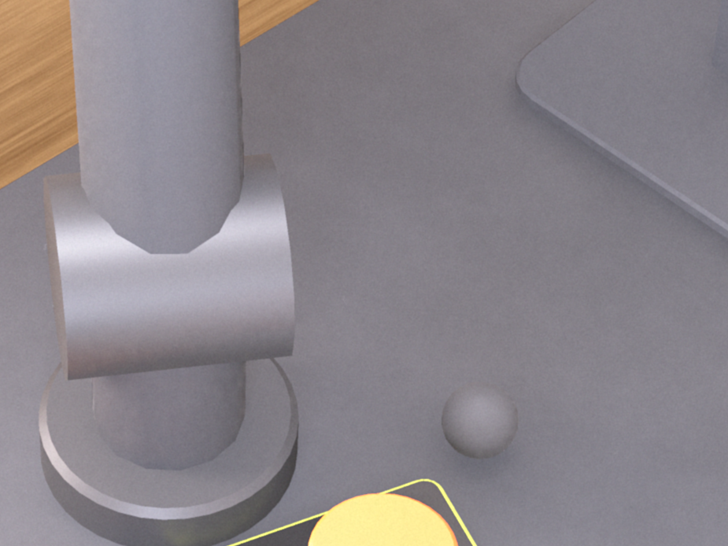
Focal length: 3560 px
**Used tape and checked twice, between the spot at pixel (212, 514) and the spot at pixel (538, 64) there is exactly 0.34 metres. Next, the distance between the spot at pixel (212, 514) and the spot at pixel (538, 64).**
0.34 metres

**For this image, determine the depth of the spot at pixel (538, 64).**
1.79 metres

